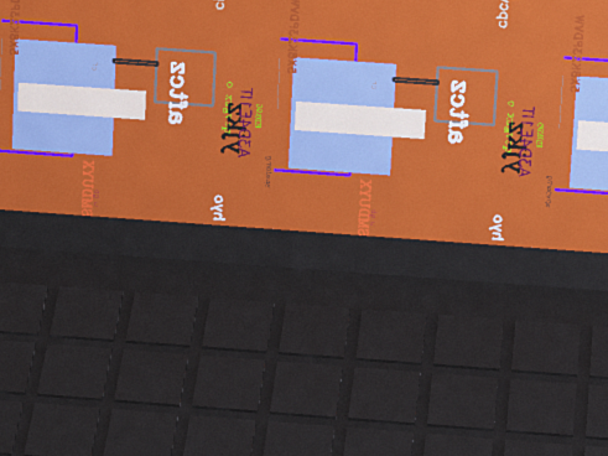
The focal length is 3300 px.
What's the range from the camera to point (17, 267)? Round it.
About 83 cm from the camera.
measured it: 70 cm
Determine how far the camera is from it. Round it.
It's 70 cm away.
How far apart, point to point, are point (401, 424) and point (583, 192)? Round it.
I get 6 cm.
